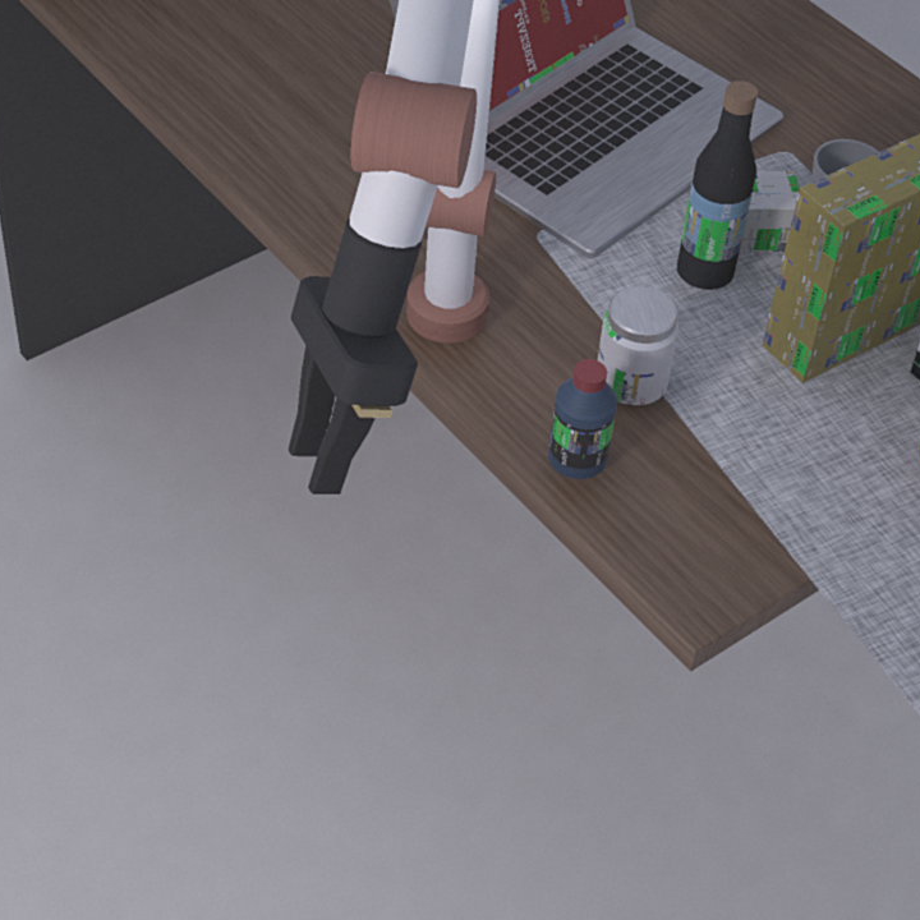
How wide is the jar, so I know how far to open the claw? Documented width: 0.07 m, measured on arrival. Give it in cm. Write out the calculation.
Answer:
True size = 7.0 cm (from the question)
No estimate is needed, so the answer is 7.0 cm.
